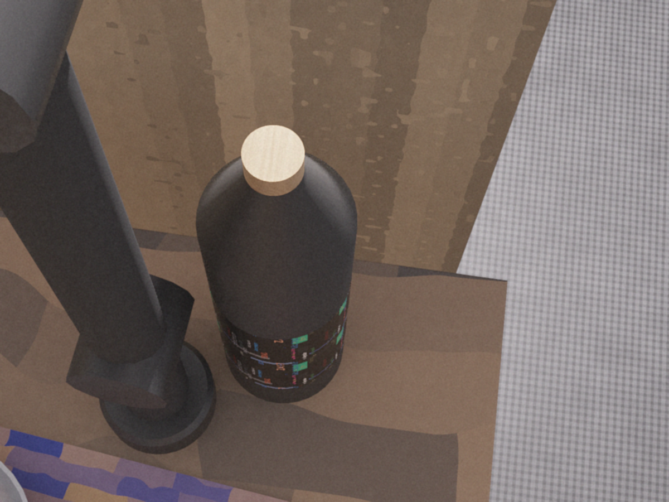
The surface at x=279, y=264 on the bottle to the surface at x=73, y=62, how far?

They're about 22.2 inches apart.

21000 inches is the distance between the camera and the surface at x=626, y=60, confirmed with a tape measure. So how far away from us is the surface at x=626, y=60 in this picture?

Roughly 78.5 inches. The 21000 inches figure must have the wrong number or unit.

